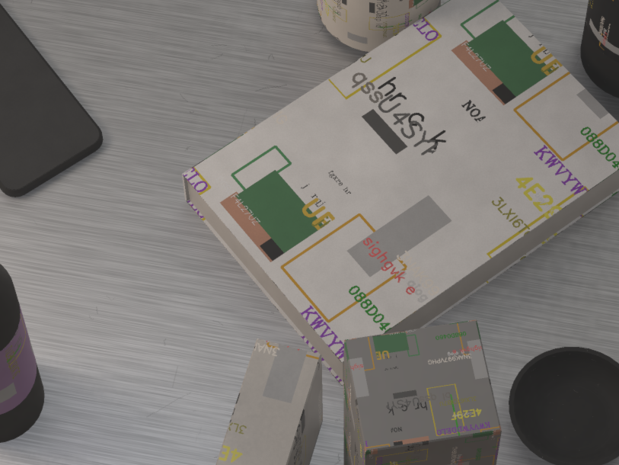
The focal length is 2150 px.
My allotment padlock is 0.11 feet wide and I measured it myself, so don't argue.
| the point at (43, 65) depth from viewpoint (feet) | 5 |
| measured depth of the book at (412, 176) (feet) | 5 |
